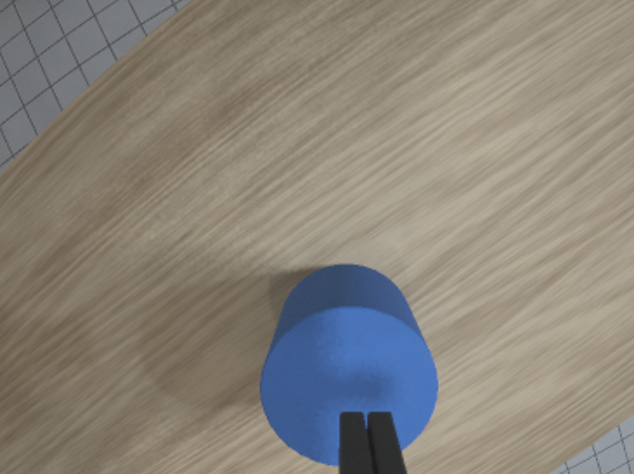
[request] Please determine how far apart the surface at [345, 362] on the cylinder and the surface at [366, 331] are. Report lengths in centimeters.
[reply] 1.2 cm
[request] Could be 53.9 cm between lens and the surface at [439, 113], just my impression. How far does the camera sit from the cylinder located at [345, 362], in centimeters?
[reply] 16.8 cm
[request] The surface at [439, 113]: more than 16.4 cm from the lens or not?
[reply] Yep
